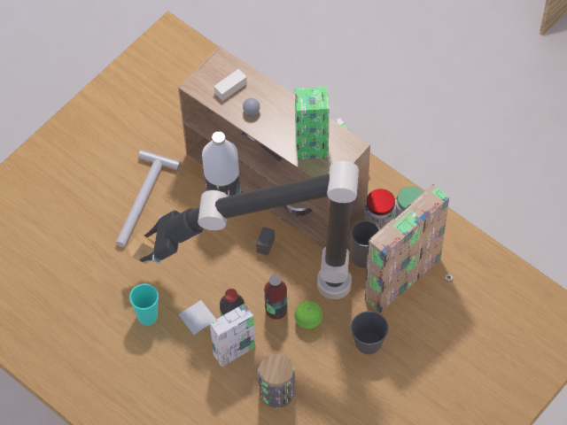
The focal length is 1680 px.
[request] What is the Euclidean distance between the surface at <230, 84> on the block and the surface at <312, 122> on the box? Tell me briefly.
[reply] roughly 0.31 m
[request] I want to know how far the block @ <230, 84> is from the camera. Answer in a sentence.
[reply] It's about 4.1 m away.
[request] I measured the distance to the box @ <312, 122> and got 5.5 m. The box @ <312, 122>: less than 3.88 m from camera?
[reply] No
